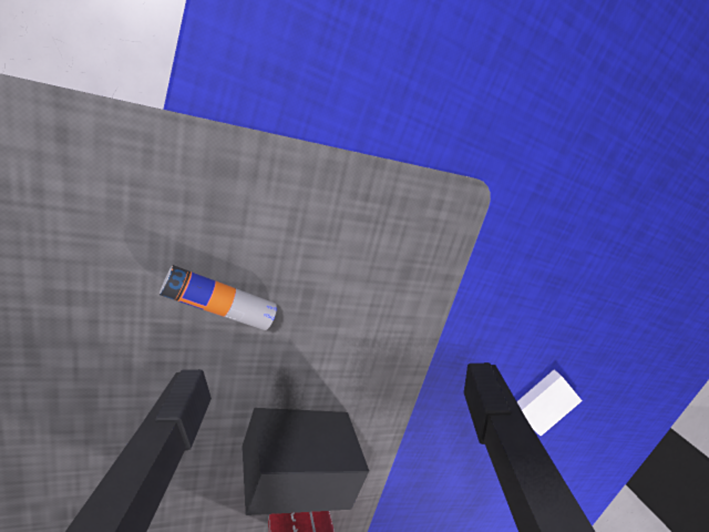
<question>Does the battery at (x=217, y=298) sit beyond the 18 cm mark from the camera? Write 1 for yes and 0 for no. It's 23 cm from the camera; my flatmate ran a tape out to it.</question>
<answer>1.</answer>
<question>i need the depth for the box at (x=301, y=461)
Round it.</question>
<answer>26 cm.</answer>
